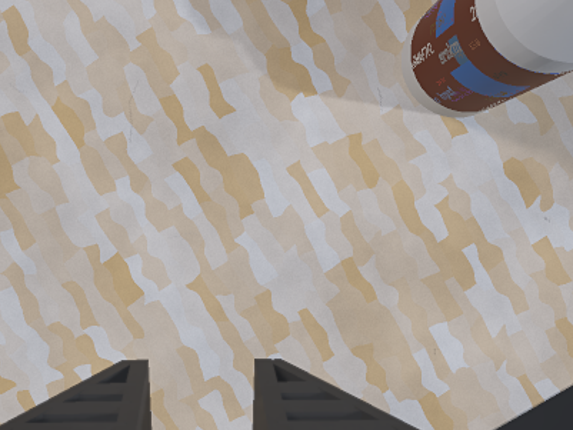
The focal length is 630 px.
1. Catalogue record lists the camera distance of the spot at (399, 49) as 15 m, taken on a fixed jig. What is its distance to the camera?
It looks closer to 14.6 in, so I'd double-check that 15 m.
